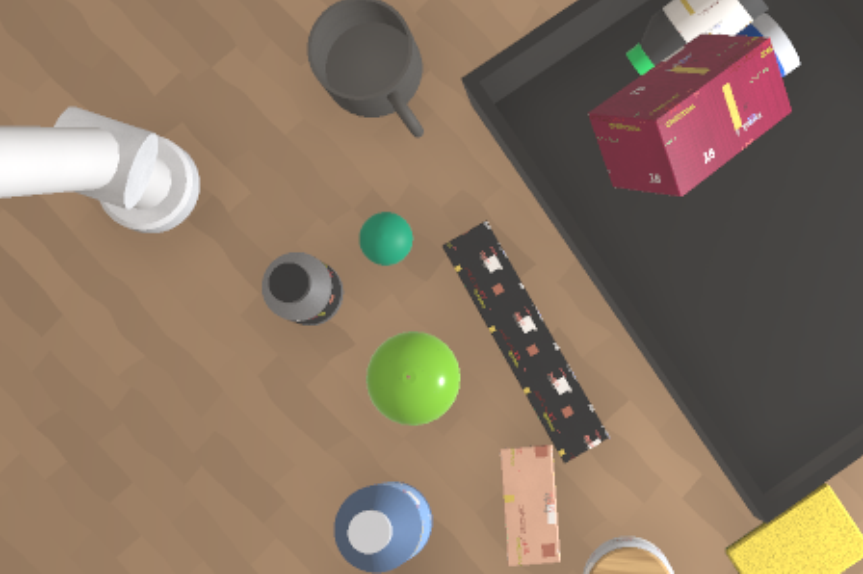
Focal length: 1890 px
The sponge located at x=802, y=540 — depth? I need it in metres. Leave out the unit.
1.46
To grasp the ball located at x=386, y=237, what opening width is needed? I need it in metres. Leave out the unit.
0.04
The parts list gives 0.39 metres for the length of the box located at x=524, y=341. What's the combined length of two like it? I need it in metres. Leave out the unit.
0.78
